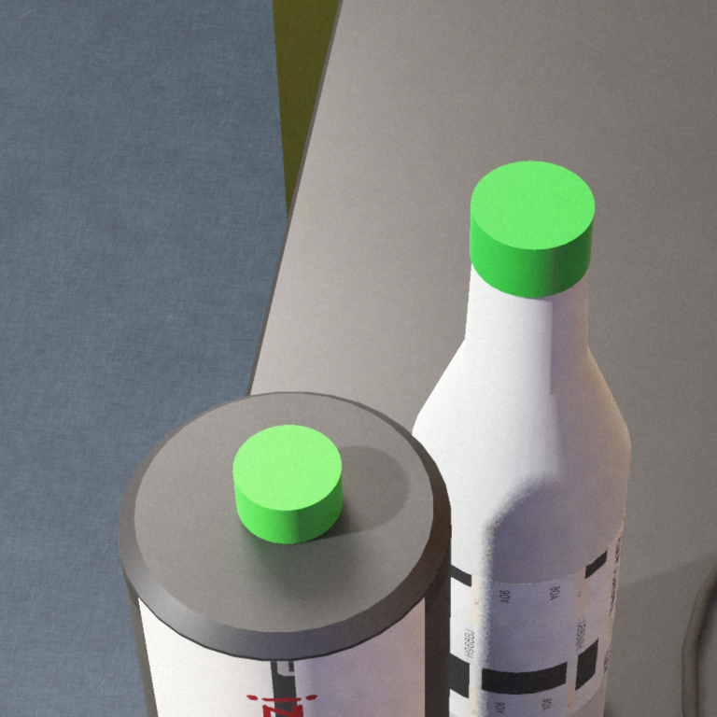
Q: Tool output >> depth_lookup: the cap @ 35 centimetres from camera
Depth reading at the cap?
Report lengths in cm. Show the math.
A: Depth = 35.0 cm (given)
There's nothing to calculate: the depth is 35.0 cm.
